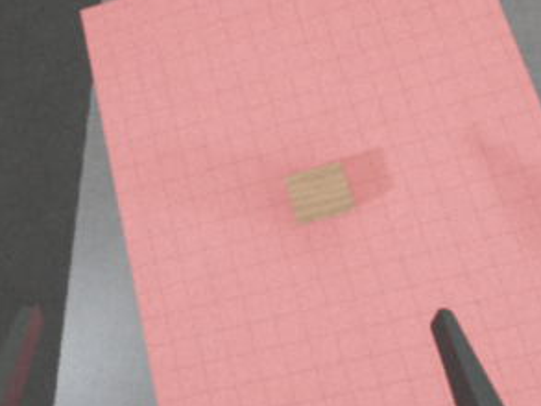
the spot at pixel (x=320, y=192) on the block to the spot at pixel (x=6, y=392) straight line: 254 millimeters
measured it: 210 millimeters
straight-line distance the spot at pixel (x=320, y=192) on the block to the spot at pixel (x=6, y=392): 210 millimeters
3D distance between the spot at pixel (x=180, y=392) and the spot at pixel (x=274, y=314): 77 millimeters
